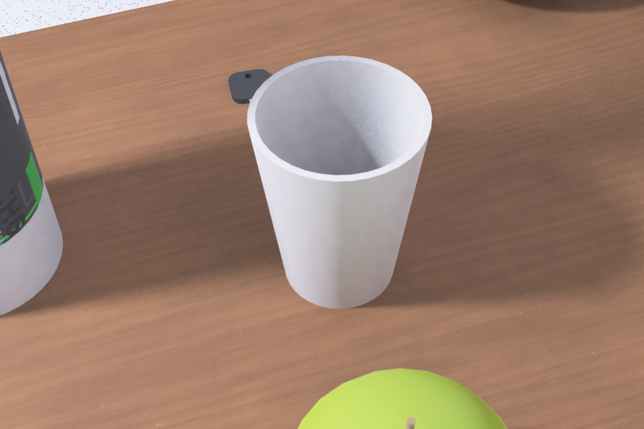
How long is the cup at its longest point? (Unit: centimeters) 10.5
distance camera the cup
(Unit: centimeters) 41.2
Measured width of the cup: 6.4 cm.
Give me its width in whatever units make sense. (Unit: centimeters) 6.4
